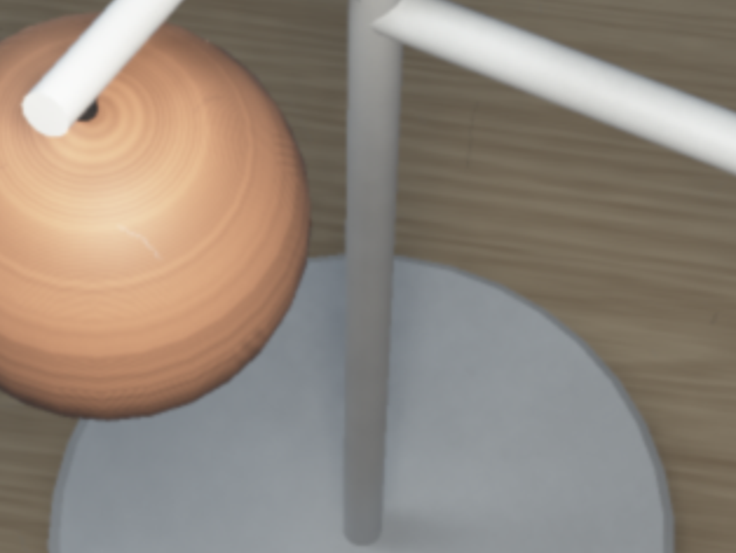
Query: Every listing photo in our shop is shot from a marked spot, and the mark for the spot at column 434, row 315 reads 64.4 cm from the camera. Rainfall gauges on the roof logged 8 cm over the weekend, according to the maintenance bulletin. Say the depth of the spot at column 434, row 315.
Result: 64.4 cm.
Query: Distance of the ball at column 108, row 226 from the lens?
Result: 32.2 cm.
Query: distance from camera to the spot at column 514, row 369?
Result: 63.8 cm.
